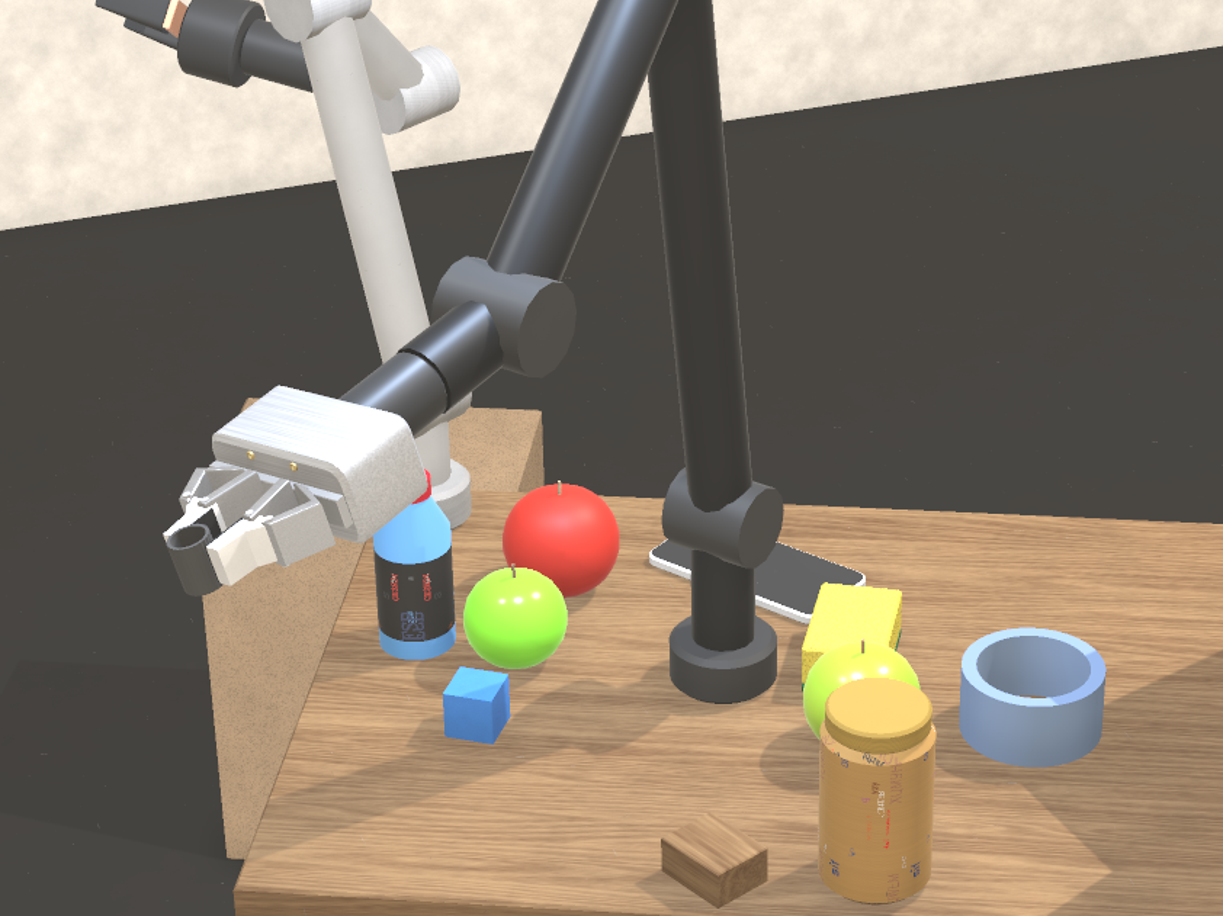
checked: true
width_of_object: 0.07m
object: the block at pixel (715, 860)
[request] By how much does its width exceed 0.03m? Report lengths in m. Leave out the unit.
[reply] 0.04
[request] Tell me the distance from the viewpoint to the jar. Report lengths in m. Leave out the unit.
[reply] 2.18
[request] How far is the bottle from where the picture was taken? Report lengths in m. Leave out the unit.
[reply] 2.48
